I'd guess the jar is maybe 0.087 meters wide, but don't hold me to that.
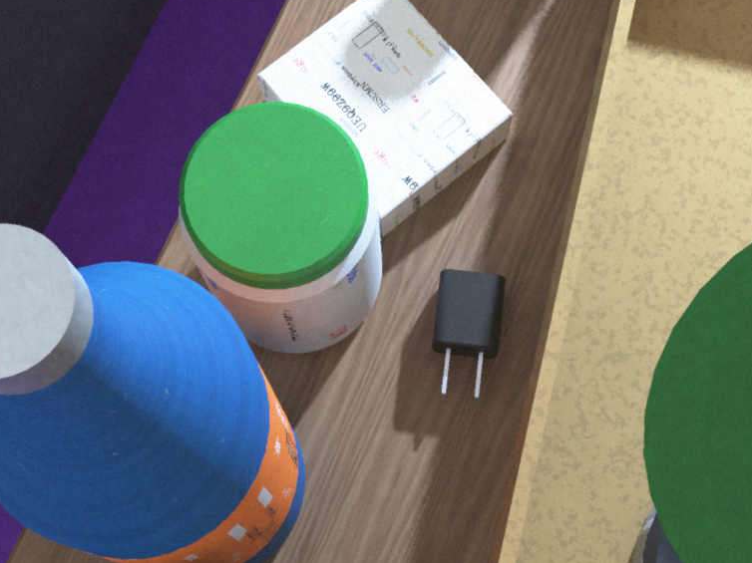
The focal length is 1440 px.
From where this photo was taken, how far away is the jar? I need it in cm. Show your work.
Real size ≈ 6.7 cm
Edges: (200, 273), (373, 178)
Apparent size = √((373 − 200)² + (273 − 178)²) = 197 px
Distance = focal length × real size / apparent size = 1440 × 6.7 / 197 = 49.0 cm
